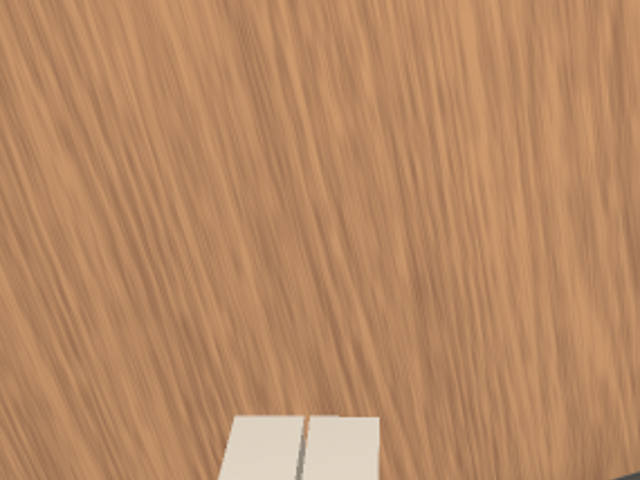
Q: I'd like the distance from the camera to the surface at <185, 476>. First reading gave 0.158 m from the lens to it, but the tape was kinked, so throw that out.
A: 0.215 m.
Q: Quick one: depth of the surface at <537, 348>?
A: 0.196 m.
